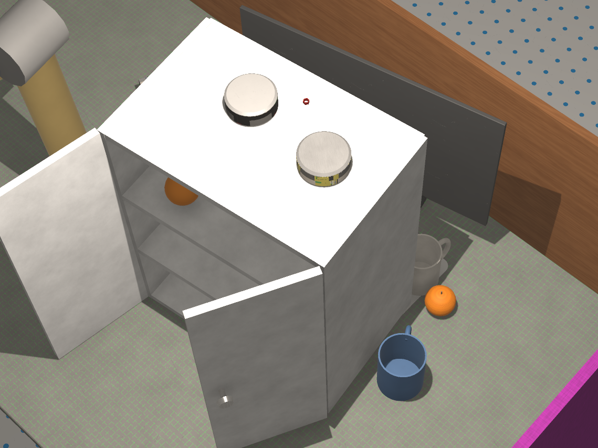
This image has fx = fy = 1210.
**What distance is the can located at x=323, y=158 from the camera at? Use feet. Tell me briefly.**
I'd estimate 6 ft.

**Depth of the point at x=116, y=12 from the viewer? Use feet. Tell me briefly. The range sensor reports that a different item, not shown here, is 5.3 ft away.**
Approximately 9.1 ft.

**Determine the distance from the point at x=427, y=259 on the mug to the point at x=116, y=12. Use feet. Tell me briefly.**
Just about 3.1 ft.

